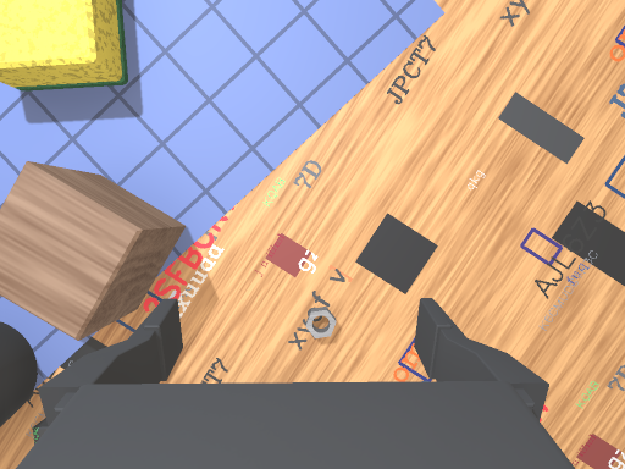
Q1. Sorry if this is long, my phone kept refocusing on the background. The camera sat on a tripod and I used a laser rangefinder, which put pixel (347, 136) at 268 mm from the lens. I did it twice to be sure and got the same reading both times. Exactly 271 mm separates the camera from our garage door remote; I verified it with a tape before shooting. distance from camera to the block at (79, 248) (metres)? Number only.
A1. 0.2

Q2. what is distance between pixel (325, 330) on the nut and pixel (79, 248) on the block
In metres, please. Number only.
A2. 0.165

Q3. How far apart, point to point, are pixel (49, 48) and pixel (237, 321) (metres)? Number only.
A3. 0.213

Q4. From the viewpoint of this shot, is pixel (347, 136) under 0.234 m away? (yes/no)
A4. No

